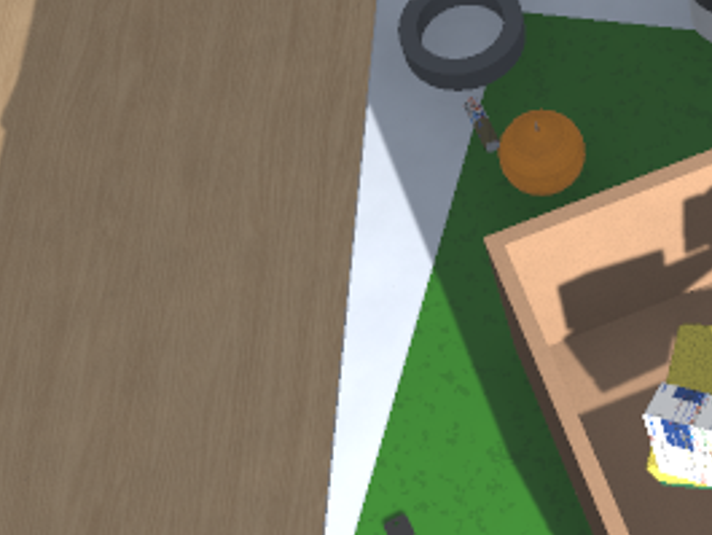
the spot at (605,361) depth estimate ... 1.164m
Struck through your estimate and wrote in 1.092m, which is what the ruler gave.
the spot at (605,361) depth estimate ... 1.092m
